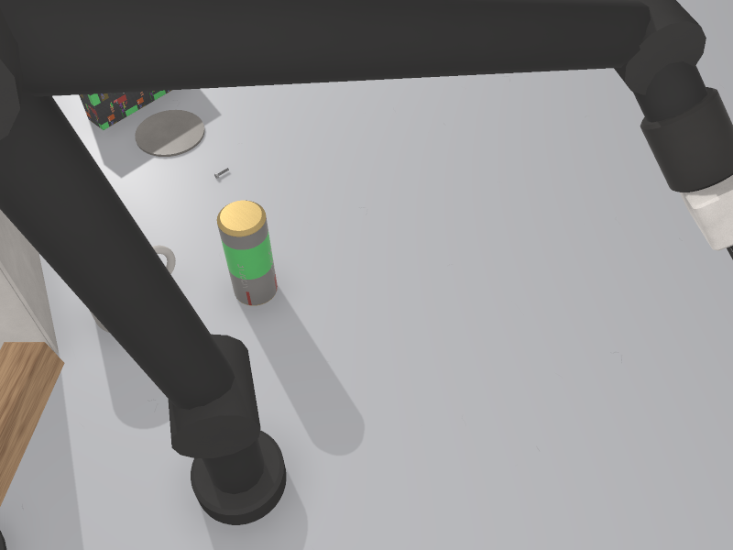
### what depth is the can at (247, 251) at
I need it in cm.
76.8 cm.

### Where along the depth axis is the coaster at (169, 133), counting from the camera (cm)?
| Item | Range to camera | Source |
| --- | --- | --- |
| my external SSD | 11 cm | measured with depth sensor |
104.1 cm.

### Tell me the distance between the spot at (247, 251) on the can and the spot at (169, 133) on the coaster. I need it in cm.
36.6 cm.

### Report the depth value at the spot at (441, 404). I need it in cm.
76.9 cm.

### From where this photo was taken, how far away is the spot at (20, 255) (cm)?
78.4 cm.

